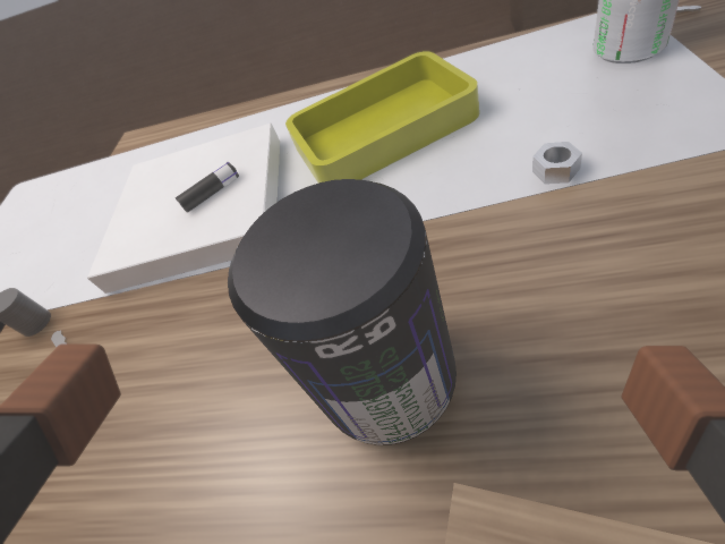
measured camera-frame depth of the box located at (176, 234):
13 inches
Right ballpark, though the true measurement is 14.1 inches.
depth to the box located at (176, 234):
14.1 inches
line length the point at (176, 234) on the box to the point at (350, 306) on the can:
10.4 inches
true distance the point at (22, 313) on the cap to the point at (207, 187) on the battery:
6.9 inches
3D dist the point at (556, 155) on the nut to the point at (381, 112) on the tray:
6.9 inches
